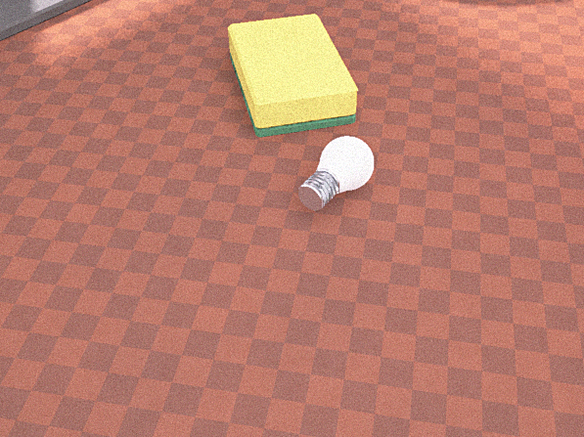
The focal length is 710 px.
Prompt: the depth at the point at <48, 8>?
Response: 54.8 centimeters.

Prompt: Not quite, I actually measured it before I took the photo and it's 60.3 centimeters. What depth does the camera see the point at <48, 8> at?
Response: 60.3 centimeters.

